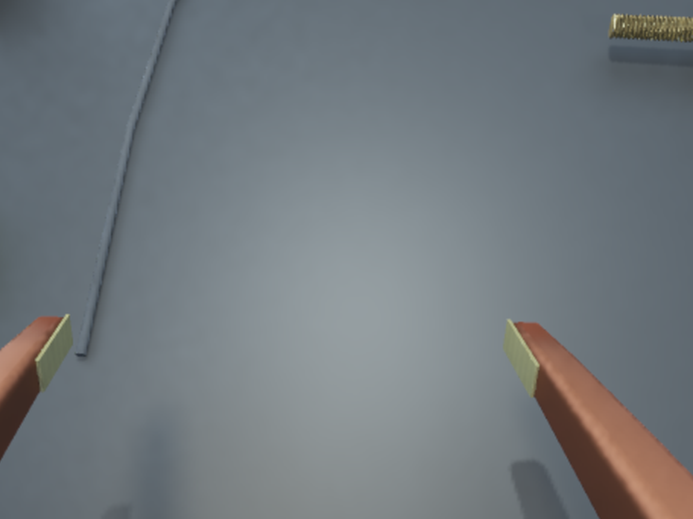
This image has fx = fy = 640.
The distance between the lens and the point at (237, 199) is 20.4 centimetres.
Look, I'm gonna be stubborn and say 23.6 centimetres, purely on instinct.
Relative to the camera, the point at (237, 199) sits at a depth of 20.4 centimetres.
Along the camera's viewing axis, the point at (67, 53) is 24.6 centimetres out.
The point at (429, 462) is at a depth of 16.1 centimetres.
